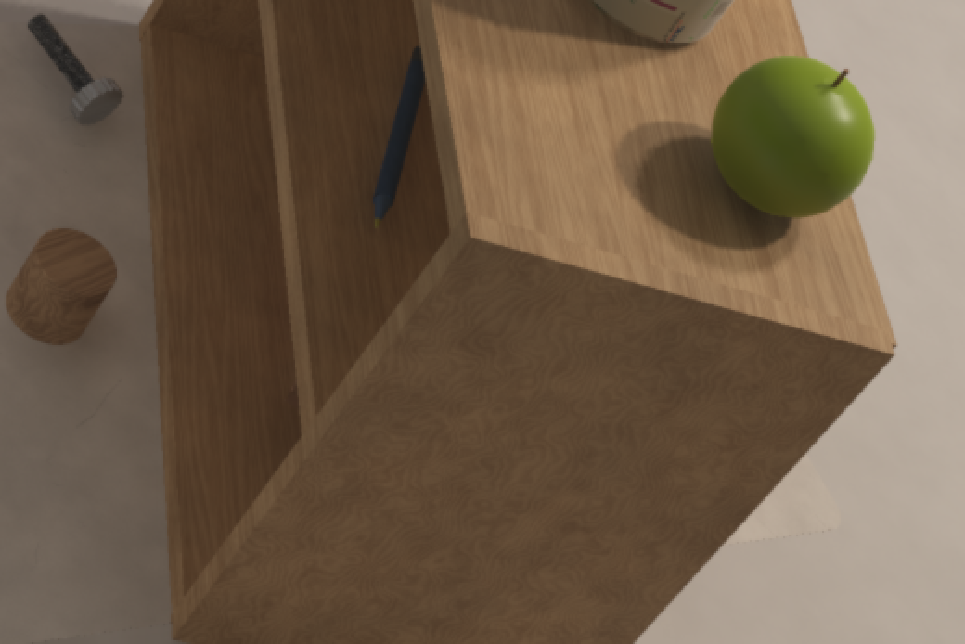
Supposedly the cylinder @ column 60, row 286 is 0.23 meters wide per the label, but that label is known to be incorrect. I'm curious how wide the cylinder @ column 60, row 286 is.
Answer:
approximately 0.04 meters
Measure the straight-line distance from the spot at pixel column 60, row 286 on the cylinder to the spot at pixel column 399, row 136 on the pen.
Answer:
approximately 0.18 meters
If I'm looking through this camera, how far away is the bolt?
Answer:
approximately 1.48 meters
